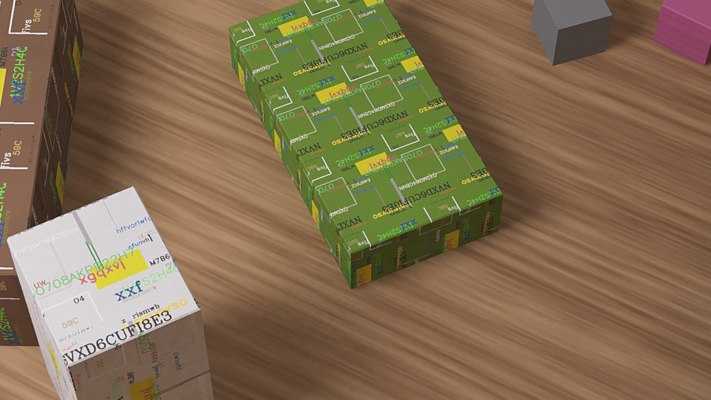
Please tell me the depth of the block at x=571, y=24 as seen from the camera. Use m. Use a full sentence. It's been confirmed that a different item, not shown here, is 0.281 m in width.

Relative to the camera, the block at x=571, y=24 sits at a depth of 0.991 m.

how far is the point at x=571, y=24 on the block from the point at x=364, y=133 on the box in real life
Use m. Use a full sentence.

Measured in 3D, the distance from the point at x=364, y=133 on the box to the point at x=571, y=24 on the block is 0.144 m.

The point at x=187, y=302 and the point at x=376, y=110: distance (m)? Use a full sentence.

Between the point at x=187, y=302 and the point at x=376, y=110, the distance is 0.22 m.

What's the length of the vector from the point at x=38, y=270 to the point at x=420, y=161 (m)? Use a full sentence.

The segment joining the point at x=38, y=270 and the point at x=420, y=161 has a length of 0.24 m.

